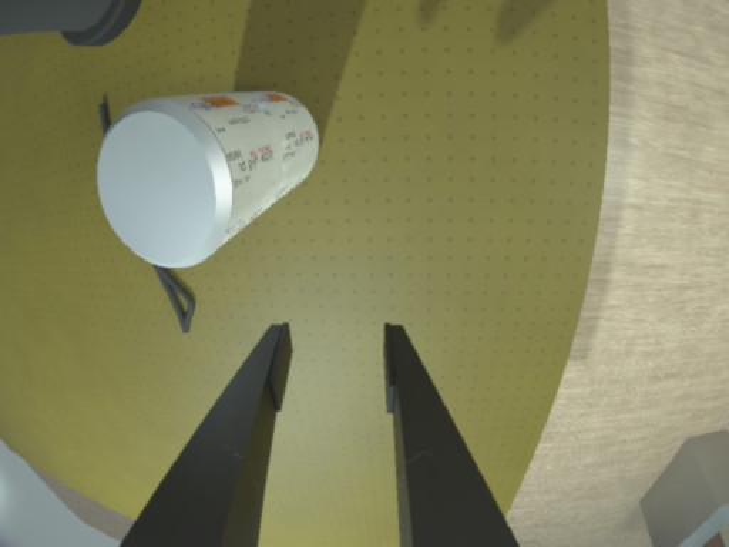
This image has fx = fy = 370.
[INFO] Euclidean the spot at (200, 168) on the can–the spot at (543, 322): 25cm.
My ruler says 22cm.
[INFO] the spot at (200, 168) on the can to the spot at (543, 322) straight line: 22cm.
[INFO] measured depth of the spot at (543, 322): 23cm.
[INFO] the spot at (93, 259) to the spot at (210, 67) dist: 20cm.
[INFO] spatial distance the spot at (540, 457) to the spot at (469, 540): 134cm.
